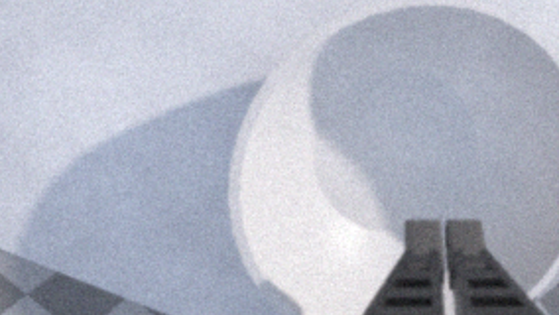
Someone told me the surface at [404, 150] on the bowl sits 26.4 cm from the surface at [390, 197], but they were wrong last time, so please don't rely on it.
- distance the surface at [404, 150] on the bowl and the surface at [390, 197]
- That's roughly 1.8 cm.
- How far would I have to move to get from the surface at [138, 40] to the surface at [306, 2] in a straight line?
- They're about 5.1 cm apart.
